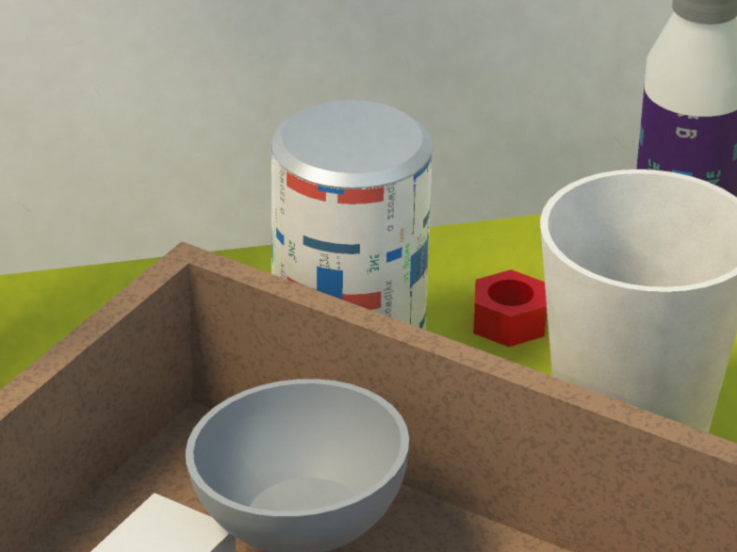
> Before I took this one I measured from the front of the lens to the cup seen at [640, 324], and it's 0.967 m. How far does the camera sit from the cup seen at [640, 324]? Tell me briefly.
0.967 m from the camera.
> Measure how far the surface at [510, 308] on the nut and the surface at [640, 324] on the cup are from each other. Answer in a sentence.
It comes to 0.141 m.
